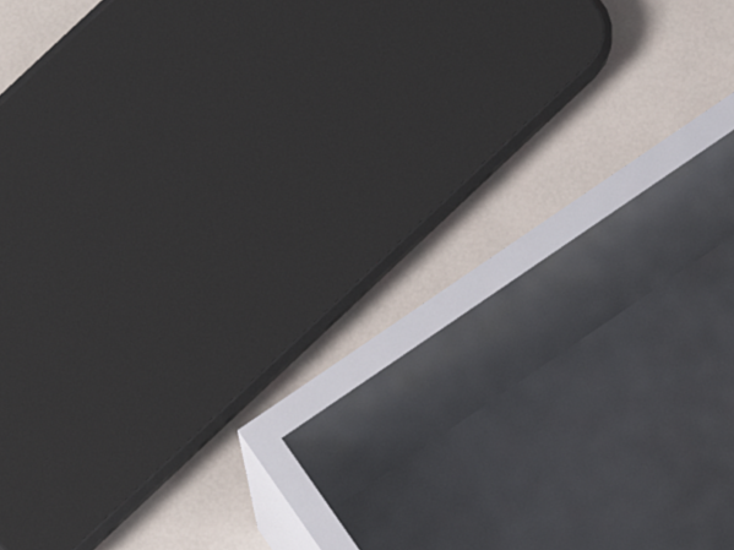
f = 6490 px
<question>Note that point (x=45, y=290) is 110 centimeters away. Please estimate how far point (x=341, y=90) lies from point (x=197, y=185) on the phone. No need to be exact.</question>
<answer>3 centimeters</answer>
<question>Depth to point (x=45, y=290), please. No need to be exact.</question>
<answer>110 centimeters</answer>
